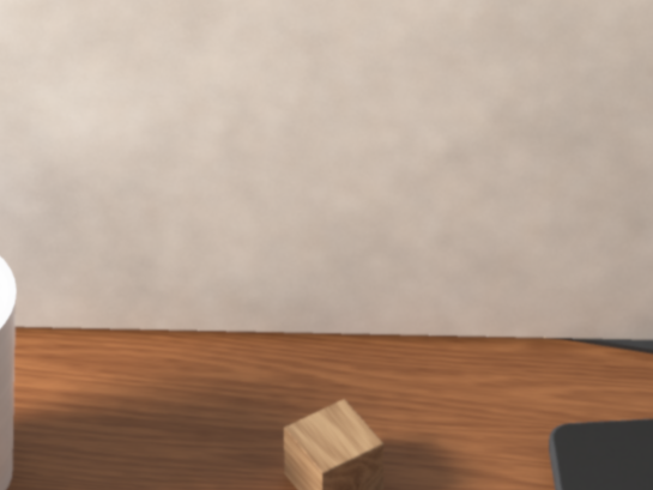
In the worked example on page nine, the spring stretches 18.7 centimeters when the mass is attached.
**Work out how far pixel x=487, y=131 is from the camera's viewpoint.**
Estimated at 109.7 centimeters.

